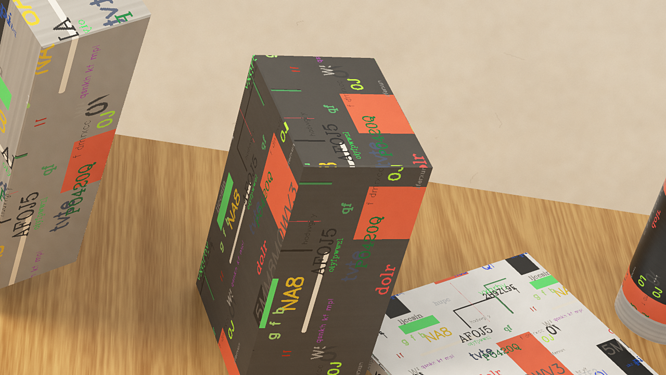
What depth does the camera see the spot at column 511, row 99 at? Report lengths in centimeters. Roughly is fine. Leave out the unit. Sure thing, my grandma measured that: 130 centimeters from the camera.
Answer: 130
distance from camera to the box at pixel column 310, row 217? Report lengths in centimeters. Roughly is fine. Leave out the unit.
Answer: 76
